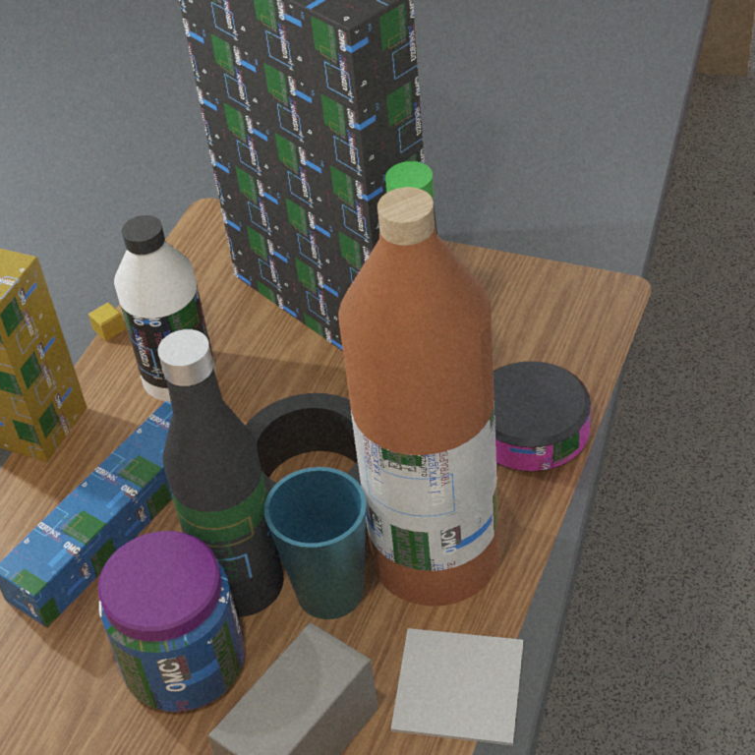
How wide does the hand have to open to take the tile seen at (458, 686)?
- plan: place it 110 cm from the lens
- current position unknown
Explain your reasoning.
Distance ≈ 91.2 cm
Edges: (399, 679), (517, 692)
Size in pixels = √((517 − 399)² + (692 − 679)²) = 119 px
Focal length ≈ 1430 px
Actual size = distance × size in pixels ÷ focal length = 91.2 × 119 ÷ 1430 = 7.6 cm
